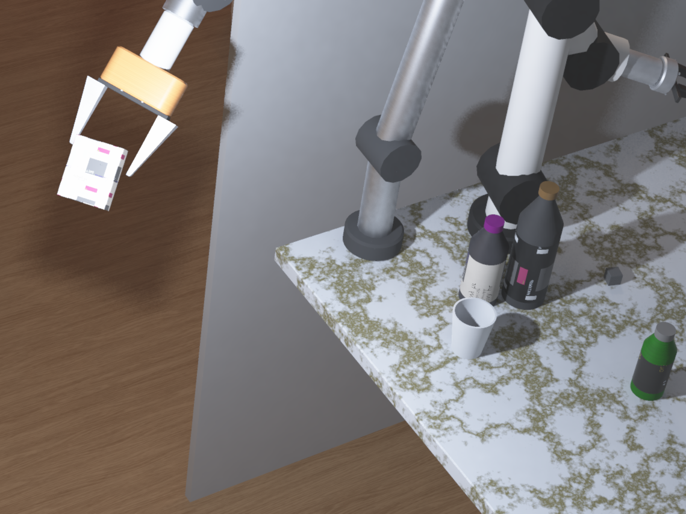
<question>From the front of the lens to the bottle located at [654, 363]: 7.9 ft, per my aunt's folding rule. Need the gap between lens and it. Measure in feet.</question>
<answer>7.9 ft</answer>
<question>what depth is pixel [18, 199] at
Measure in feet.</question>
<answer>11.8 ft</answer>
